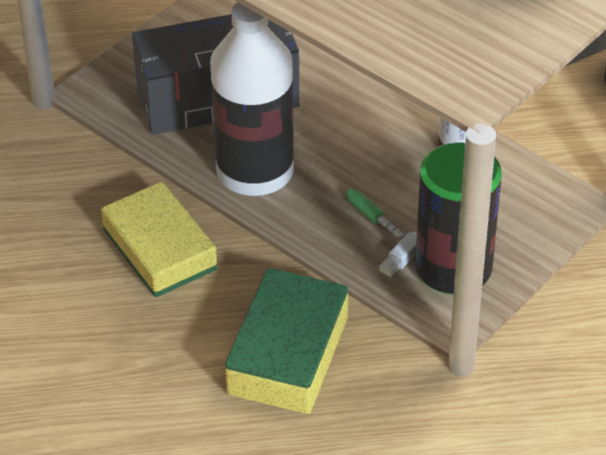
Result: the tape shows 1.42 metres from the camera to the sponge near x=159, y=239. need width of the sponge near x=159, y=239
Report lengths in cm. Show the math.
Distance from the camera ~ 142.0 cm, as given
Opposite edges: (128, 262), (190, 215)
Span in the image = sqrt((190 - 128)**2 + (262 - 215)**2) = 78 px
Focal length ~ 1940 px
True span = distance from the camera * span in the image / focal length = 142.0 * 78 / 1940 = 5.7 cm
